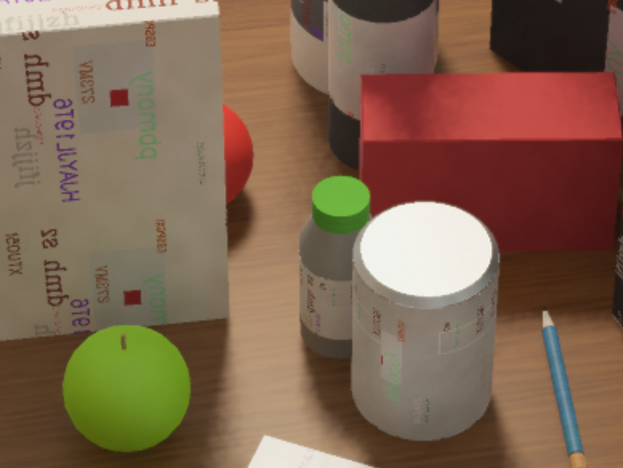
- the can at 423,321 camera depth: 144 centimetres
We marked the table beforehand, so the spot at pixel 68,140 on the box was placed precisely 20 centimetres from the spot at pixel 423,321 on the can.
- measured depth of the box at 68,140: 145 centimetres
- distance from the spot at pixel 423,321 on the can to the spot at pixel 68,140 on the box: 20 centimetres
